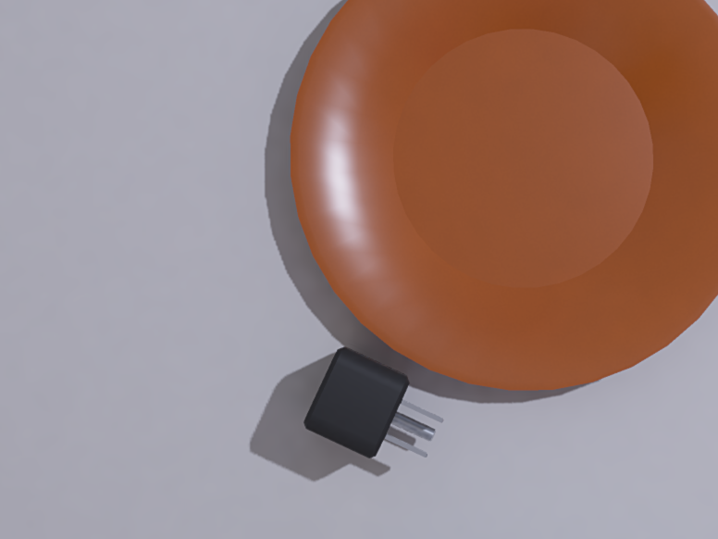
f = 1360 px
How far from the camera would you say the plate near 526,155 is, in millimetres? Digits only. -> 480
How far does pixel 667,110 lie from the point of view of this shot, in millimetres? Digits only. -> 476
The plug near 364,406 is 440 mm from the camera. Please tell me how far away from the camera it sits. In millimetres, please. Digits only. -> 440
